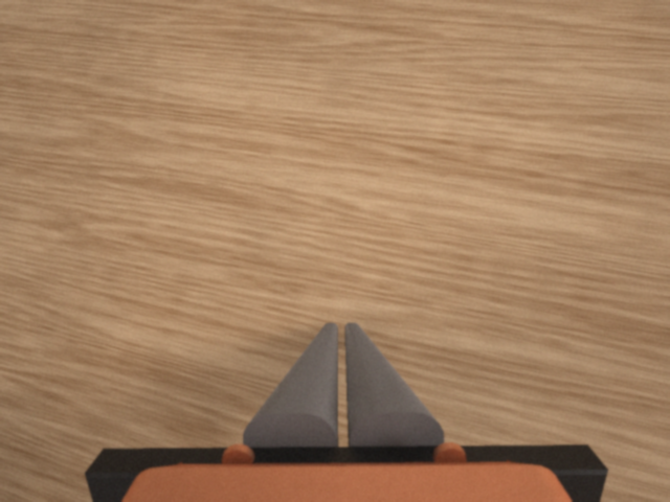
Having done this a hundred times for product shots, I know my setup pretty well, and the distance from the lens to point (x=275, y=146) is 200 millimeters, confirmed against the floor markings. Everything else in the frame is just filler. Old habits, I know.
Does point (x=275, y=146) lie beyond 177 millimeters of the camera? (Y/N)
Y
